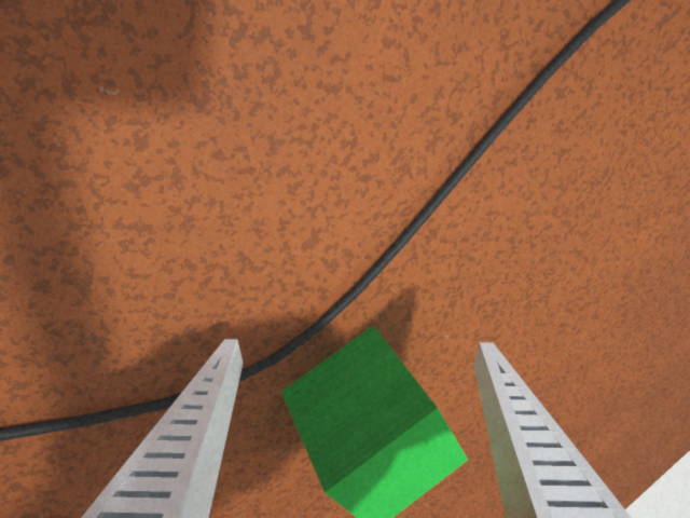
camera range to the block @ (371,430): 14 cm
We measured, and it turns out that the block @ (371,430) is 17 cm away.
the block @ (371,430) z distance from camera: 17 cm
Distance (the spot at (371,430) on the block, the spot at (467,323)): 9 cm
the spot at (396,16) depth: 14 cm
